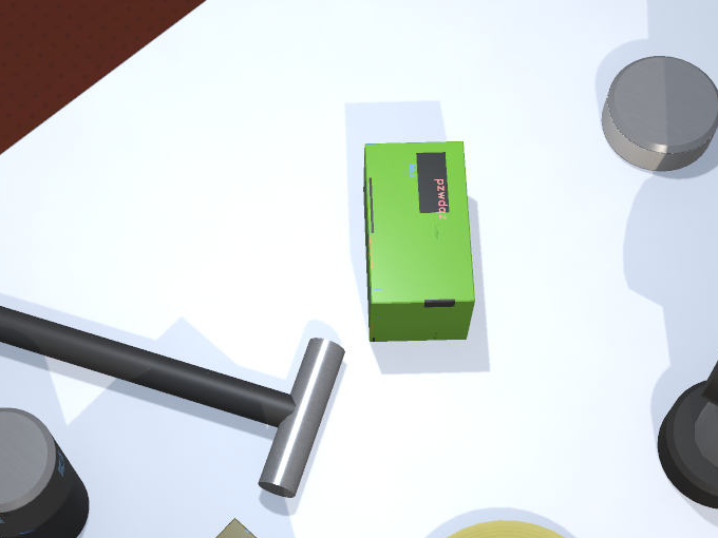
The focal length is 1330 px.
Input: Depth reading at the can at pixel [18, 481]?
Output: About 789 mm
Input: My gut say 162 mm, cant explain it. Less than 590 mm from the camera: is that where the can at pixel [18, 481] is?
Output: No
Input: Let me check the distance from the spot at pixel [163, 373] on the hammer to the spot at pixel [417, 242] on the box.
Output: About 198 mm
